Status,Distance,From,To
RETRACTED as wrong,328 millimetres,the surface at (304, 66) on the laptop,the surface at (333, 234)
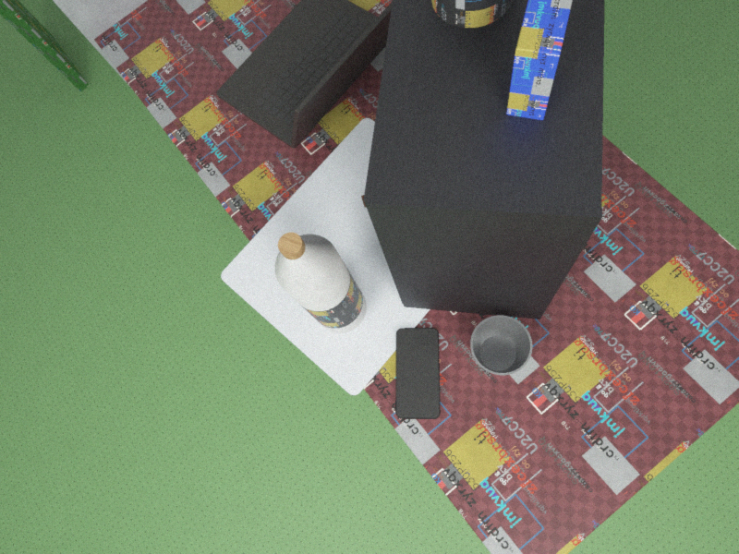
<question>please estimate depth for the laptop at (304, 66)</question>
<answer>around 1107 millimetres</answer>
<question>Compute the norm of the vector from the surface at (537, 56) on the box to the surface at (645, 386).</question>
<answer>around 587 millimetres</answer>
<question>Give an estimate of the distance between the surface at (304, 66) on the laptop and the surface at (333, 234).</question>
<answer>around 366 millimetres</answer>
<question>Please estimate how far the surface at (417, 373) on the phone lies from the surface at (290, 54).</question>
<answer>around 686 millimetres</answer>
